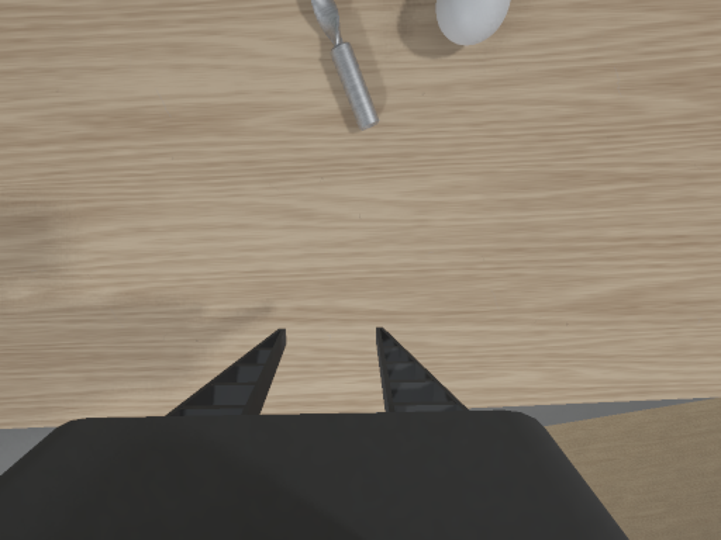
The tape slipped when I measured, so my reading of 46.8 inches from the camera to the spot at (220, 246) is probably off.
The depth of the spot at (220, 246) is 8.6 inches.
